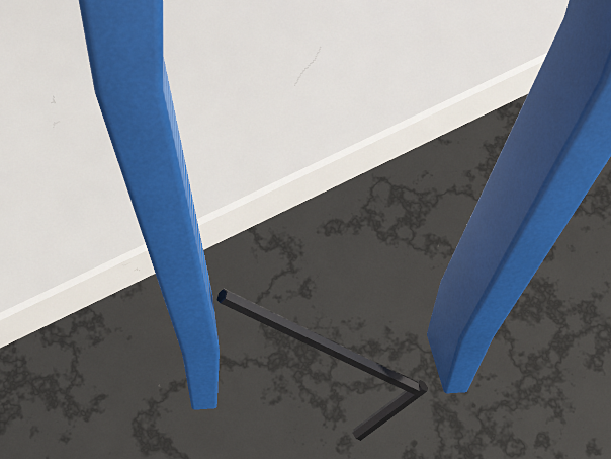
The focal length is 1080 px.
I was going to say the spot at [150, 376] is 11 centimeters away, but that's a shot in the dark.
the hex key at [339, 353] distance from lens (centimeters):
22
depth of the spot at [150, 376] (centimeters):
128
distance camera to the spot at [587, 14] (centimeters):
18
